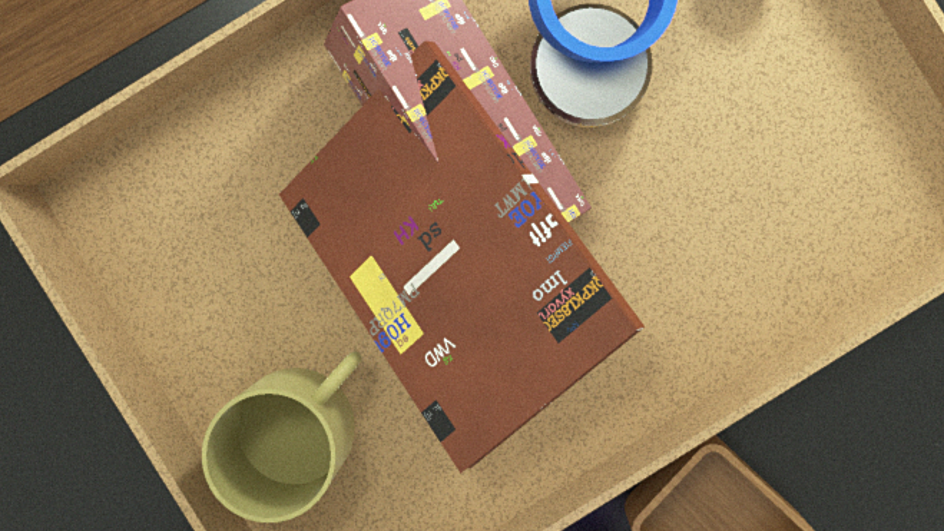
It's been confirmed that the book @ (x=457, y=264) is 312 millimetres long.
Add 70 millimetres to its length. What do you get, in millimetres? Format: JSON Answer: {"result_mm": 382}
